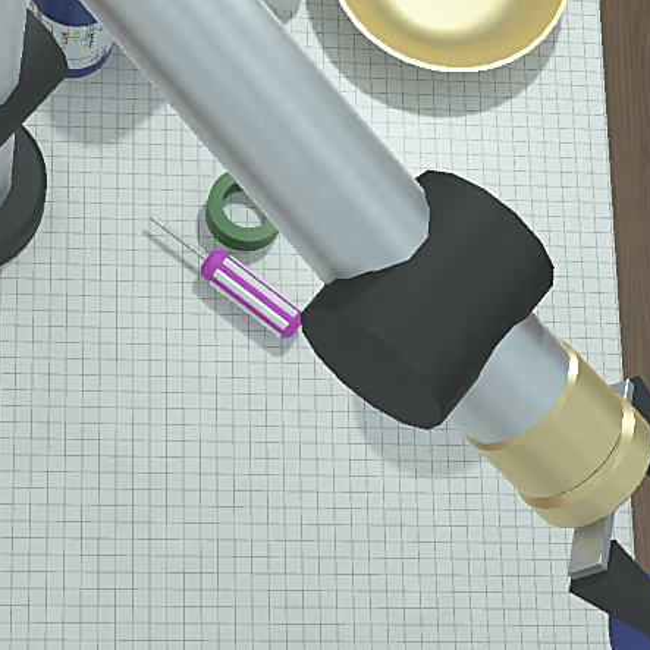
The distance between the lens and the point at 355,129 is 119.1 centimetres.
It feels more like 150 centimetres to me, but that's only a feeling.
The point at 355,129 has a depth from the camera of 119.1 centimetres.
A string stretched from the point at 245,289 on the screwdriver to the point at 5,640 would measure 25.9 centimetres.
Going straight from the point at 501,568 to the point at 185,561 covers 19.3 centimetres.
